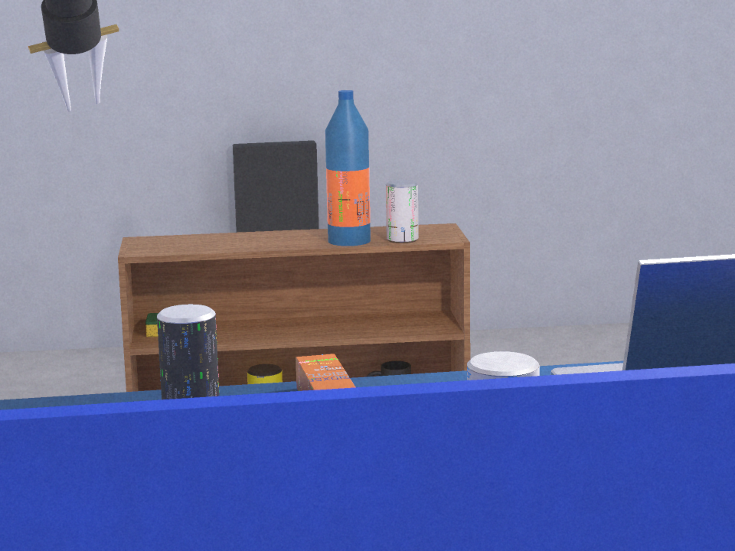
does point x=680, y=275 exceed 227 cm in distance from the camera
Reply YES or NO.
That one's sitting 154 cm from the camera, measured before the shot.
NO
